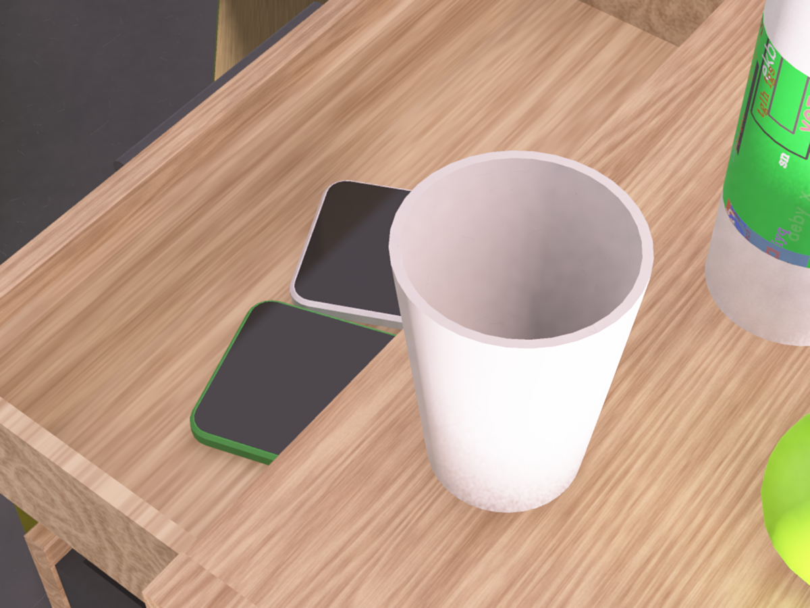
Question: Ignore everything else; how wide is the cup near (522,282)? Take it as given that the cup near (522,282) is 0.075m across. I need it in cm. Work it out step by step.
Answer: Real size = 7.5 cm (from the question)
Answer: 7.5 cm
